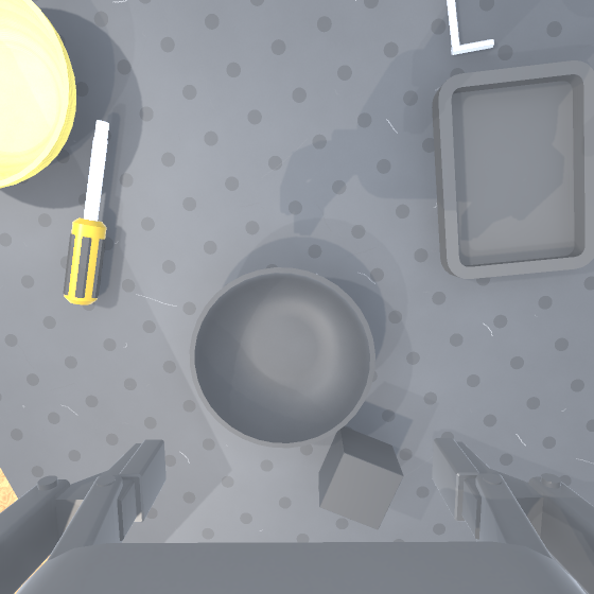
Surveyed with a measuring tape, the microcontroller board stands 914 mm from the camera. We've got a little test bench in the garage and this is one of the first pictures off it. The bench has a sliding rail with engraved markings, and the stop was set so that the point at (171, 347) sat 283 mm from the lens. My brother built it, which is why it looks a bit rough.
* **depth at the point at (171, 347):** 283 mm
